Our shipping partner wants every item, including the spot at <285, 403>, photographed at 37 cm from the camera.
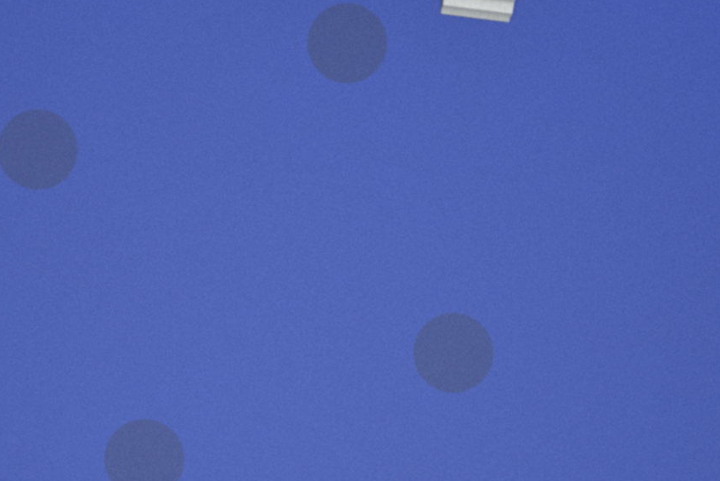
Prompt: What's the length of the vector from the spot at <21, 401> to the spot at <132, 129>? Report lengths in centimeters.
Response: 5 cm

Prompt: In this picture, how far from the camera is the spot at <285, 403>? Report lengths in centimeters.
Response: 30.5 cm

